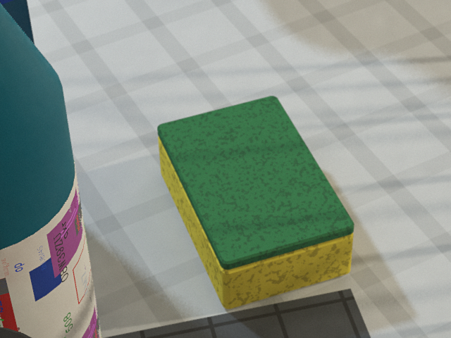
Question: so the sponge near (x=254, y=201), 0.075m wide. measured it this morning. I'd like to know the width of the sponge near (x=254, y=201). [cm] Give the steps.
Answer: Physical size ≈ 7.5 cm (your figure)
So the width is 7.5 cm.
